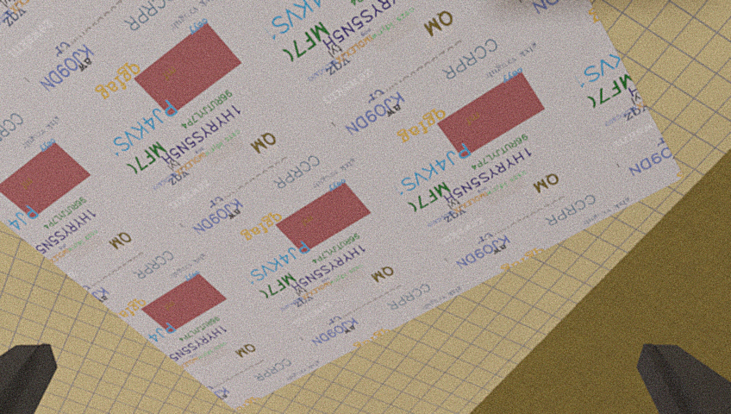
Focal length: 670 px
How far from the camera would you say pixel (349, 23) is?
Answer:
206 millimetres or so.
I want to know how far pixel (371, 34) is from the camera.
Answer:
It's about 207 millimetres away.
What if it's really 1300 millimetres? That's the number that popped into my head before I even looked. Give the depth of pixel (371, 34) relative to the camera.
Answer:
207 millimetres, roughly.
